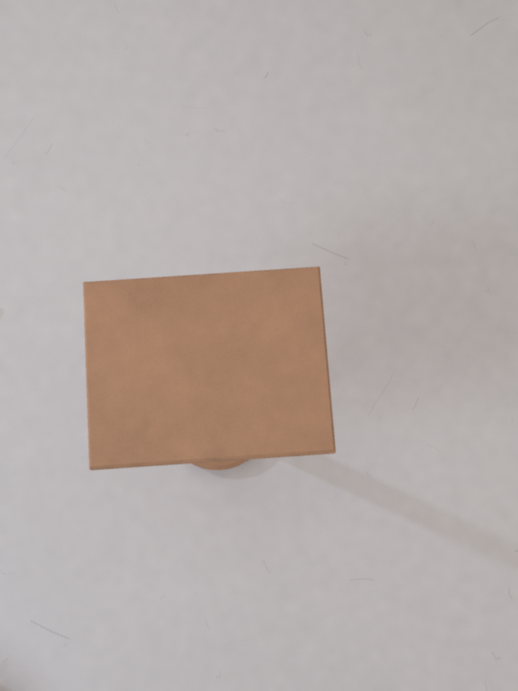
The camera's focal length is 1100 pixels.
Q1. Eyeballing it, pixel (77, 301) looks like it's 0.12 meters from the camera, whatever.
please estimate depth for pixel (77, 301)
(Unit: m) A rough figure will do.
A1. 0.67

